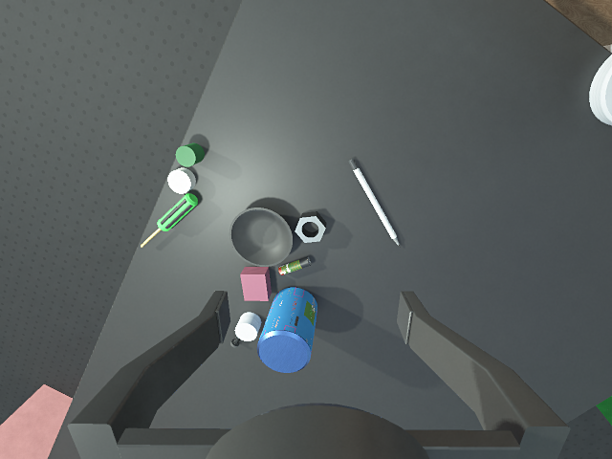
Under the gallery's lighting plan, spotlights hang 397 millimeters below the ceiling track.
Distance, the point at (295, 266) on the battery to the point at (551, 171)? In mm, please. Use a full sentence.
Going straight from the point at (295, 266) on the battery to the point at (551, 171) covers 359 millimeters.
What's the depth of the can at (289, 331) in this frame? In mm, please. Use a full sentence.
The distance from the camera to the can at (289, 331) is 412 millimeters.
